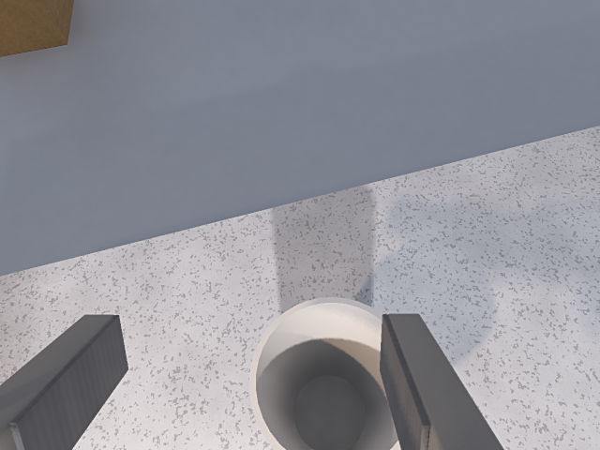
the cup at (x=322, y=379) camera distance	262 millimeters.
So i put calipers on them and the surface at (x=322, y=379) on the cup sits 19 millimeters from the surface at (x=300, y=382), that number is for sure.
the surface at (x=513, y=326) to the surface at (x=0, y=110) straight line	2365 millimeters.
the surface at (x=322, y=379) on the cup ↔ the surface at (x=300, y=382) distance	19 millimeters.
